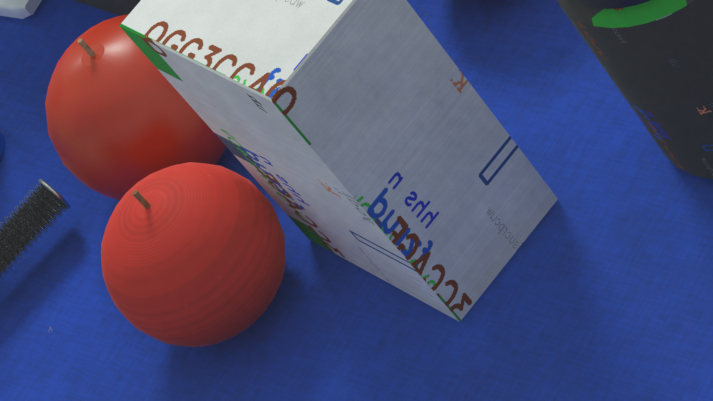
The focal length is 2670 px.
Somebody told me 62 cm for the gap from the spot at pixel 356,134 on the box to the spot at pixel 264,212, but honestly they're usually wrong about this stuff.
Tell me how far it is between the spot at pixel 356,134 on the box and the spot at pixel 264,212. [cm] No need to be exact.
11
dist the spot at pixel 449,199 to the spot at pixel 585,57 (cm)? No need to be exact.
12
